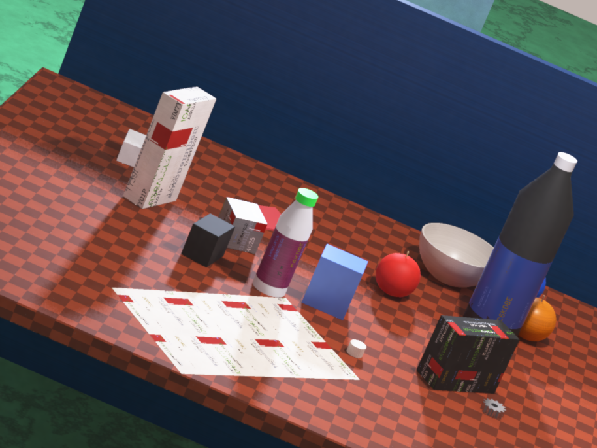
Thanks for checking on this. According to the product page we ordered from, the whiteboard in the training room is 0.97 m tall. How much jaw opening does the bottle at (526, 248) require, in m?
0.09 m

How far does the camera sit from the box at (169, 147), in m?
3.32 m

